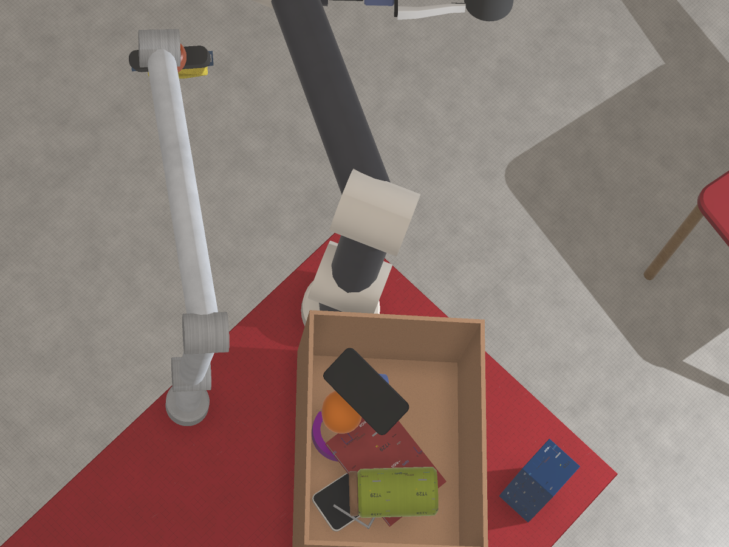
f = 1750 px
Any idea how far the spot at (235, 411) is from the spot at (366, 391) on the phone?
roughly 0.27 m
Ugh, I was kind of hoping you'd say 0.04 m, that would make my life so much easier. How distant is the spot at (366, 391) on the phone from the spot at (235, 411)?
roughly 0.27 m
